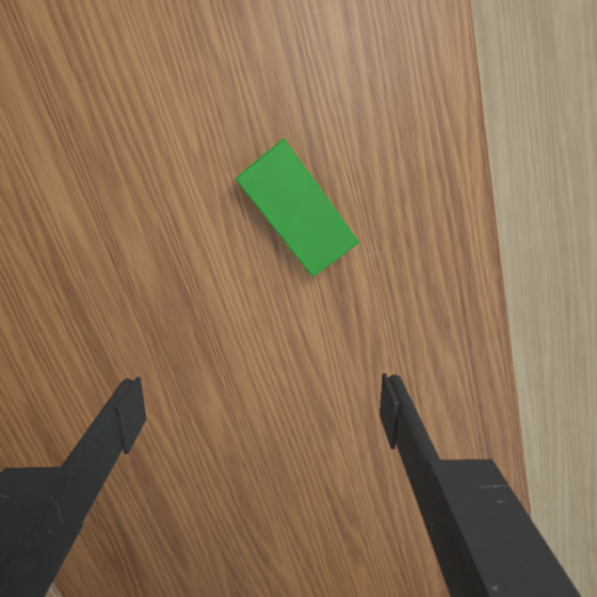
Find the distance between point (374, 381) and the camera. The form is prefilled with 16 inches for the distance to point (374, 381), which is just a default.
15.6 inches
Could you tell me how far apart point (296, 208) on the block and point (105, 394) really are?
9.6 inches
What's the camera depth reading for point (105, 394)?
15.5 inches
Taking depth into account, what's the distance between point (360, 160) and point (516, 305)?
41.1 inches
